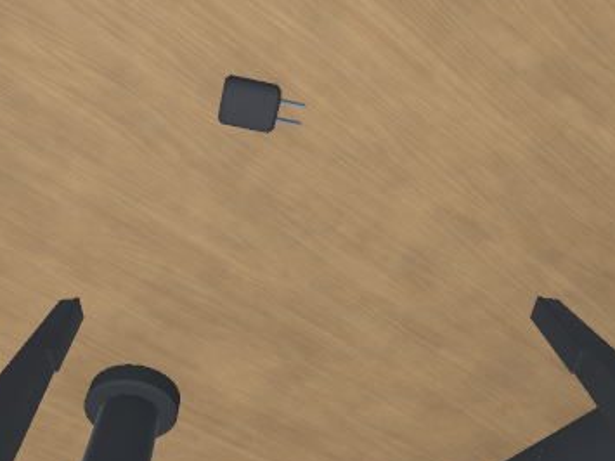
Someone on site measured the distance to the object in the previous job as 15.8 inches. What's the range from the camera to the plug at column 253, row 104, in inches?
10.7
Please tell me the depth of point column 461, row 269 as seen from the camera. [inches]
15.5
